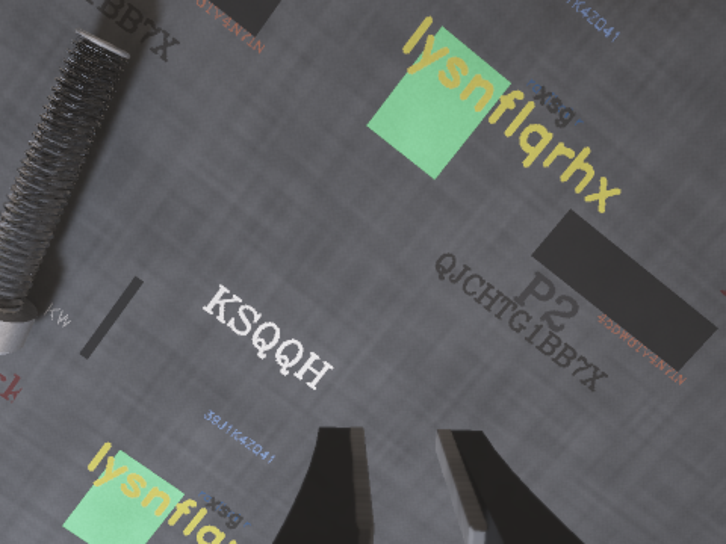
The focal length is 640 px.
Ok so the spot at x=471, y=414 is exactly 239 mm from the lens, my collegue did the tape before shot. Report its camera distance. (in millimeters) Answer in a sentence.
The depth is 239 mm.
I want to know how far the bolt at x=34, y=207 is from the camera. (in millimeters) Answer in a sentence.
It's 197 mm away.
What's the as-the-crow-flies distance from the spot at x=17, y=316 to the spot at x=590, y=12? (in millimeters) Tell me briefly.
213 mm
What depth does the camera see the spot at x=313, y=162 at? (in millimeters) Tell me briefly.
219 mm.
